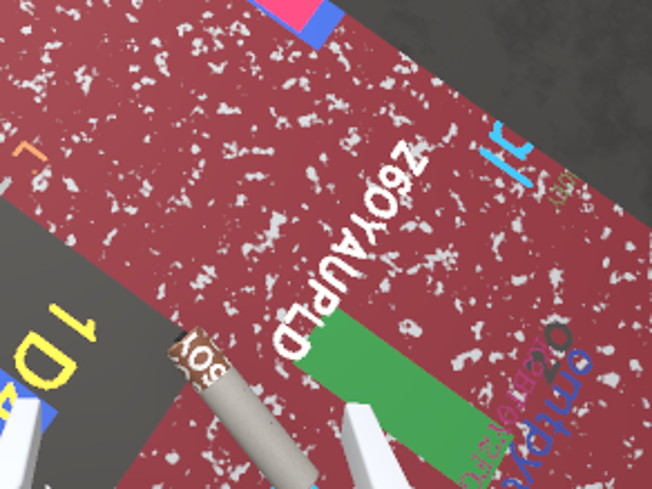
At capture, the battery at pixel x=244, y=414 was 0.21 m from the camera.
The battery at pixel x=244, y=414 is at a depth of 0.21 m.
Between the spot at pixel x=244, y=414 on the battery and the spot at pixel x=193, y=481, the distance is 0.024 m.
